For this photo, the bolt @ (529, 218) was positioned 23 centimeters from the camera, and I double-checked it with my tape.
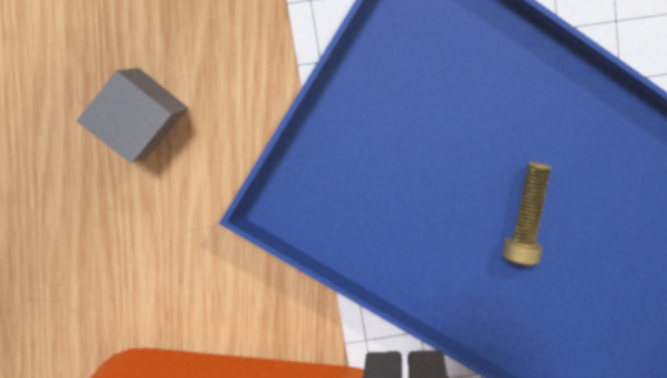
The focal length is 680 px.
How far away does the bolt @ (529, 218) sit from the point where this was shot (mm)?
230
